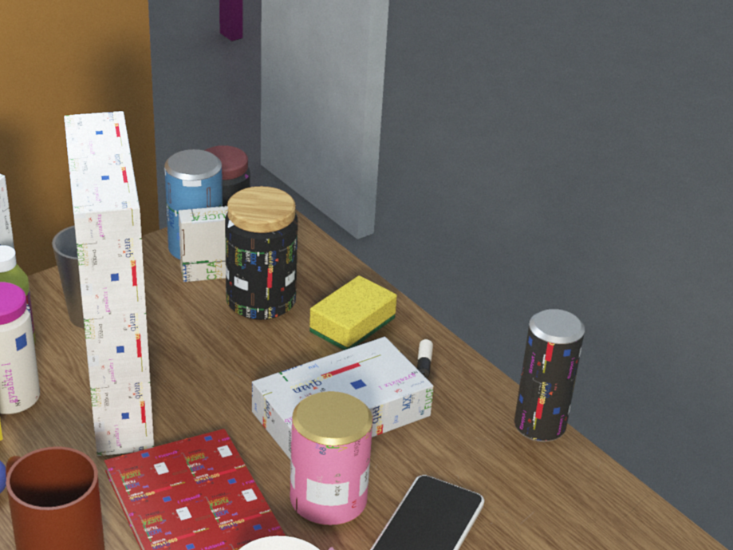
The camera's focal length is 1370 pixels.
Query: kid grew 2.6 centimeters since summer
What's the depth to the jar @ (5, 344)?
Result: around 135 centimeters
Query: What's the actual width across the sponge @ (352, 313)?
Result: around 6 centimeters
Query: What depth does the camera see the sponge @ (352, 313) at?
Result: around 150 centimeters
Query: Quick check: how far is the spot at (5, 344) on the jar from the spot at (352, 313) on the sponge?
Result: around 38 centimeters
